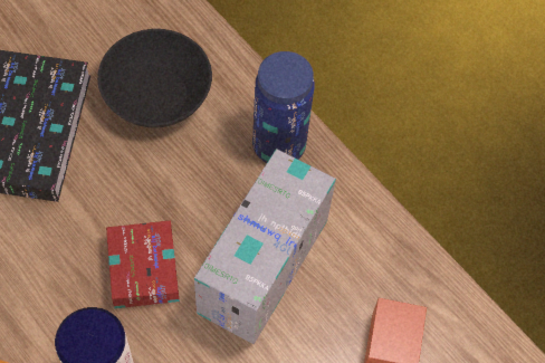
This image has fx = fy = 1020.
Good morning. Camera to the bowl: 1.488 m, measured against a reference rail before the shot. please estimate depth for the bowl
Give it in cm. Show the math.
Depth = 148.8 cm, as given
So the depth is 148.8 cm.
